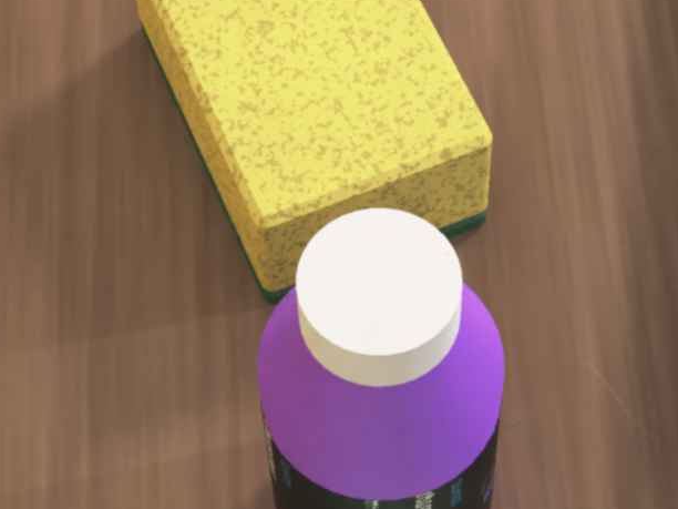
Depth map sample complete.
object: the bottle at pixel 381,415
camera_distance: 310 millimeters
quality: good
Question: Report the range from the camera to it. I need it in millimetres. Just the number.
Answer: 310

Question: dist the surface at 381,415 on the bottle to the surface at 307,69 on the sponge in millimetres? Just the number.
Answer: 98

